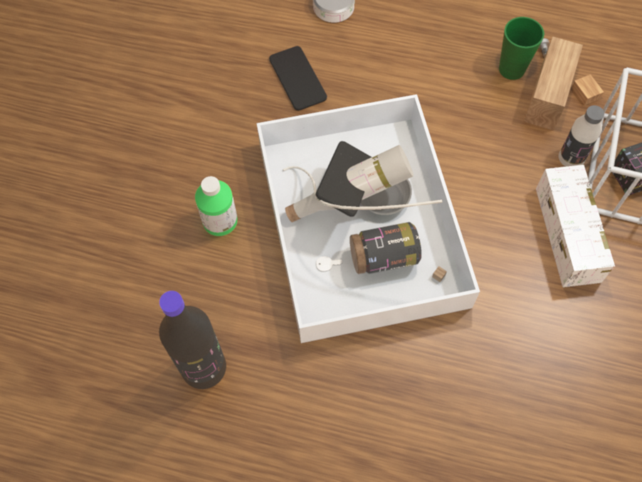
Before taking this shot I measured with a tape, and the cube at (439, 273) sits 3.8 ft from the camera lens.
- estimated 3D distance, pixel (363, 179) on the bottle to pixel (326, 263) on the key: 0.5 ft
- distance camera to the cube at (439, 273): 3.8 ft
